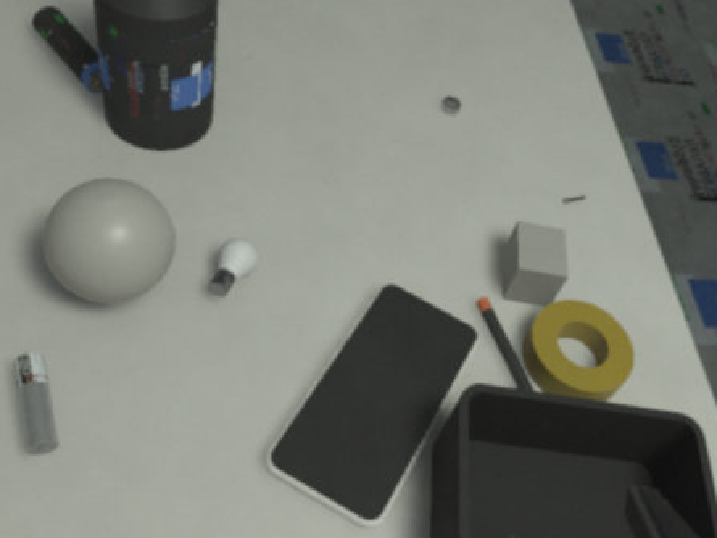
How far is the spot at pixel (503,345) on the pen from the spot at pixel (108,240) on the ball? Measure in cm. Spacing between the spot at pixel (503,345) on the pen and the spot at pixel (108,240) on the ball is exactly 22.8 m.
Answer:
22.8 m can't be right. It looks like about 22.8 centimeters.
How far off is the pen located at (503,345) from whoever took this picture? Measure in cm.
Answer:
48.6 centimeters
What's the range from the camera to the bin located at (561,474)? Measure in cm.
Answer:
44.7 centimeters
